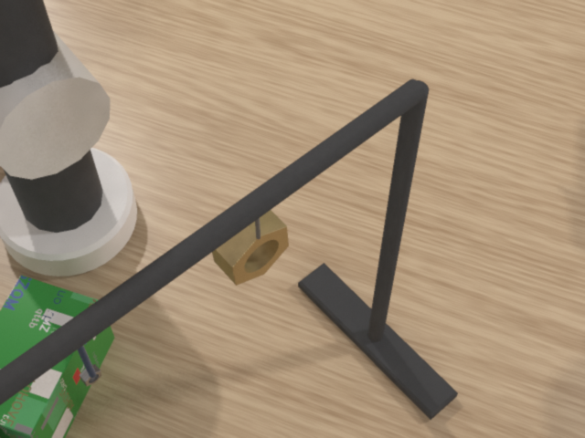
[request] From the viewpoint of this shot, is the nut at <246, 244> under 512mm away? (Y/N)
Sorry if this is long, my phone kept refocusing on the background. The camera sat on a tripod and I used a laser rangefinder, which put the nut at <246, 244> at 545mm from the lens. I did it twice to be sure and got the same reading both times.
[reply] N
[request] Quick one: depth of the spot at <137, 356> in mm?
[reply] About 846mm
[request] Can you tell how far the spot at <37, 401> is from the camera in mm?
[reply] About 744mm
